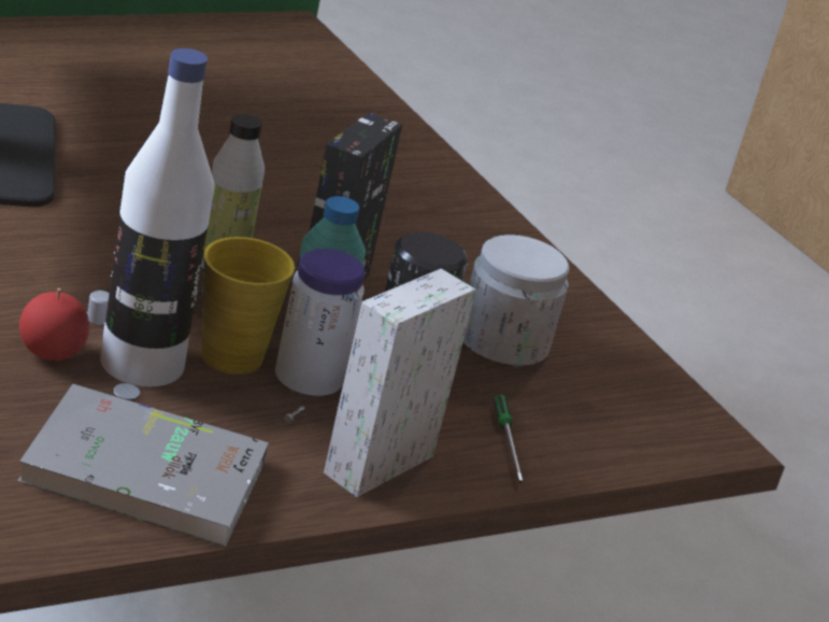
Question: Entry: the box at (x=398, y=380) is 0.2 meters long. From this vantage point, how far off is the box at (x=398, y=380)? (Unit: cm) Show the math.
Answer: Physical span: about 20.0 cm (from the question)
Edges: (368, 489), (424, 276)
Span in pixels = sqrt((424 - 368)^2 + (489 - 276)^2) = 220 px
Focal length: about 1690 px
Depth = focal length * physical span / span in pixels = 1690 * 20.0 / 220 = 153.6 cm
